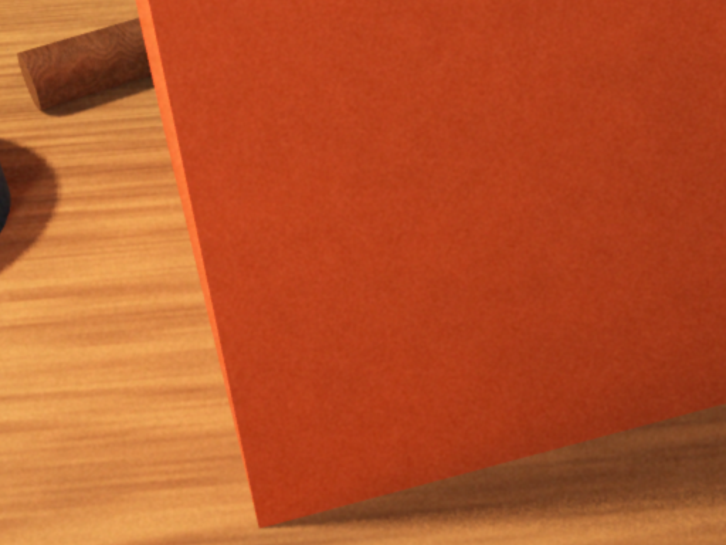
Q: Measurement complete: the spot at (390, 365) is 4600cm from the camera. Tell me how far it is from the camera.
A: 4600cm can't be right. It looks like about 21.9cm.
